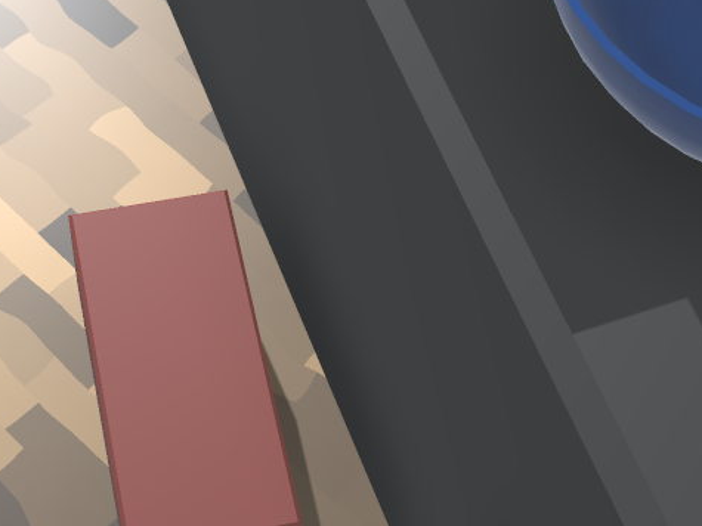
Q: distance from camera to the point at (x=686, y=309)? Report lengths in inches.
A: 21.7 inches
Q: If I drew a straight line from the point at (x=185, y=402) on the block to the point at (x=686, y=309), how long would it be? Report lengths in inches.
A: 5.9 inches
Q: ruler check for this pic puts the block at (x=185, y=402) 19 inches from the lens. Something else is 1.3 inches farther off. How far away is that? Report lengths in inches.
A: 20.3 inches
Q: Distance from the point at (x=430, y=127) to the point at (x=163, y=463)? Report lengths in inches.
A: 5.5 inches
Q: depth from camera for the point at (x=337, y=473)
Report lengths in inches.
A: 20.4 inches
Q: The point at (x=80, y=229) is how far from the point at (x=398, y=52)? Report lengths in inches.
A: 6 inches
